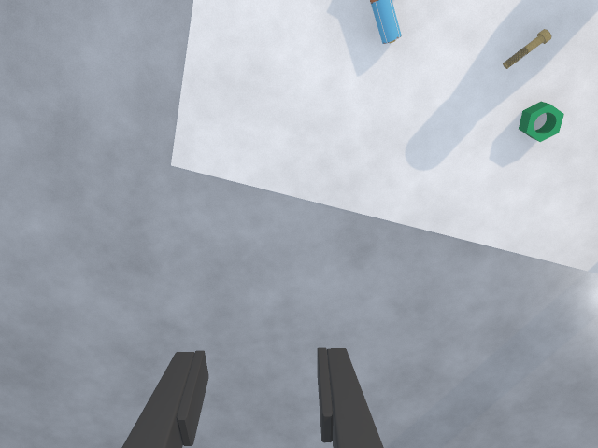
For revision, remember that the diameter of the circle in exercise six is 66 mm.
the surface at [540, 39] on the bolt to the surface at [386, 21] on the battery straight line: 116 mm
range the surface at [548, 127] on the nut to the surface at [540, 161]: 31 mm
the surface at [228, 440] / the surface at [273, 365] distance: 138 mm
